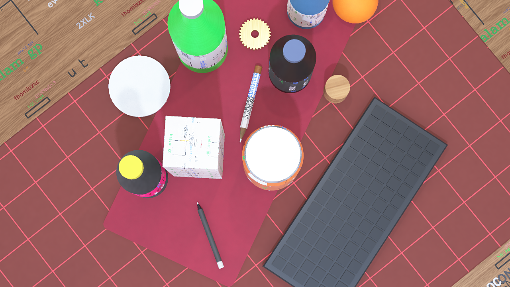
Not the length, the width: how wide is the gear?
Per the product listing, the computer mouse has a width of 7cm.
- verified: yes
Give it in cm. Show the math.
Distance ≈ 164.6 cm
Edges: (239, 34), (269, 34)
Apparent size = 269 − 239 = 30 px
Focal length ≈ 1100 px
Actual size = distance × apparent size / focal length = 164.6 × 30 / 1100 = 4.5 cm
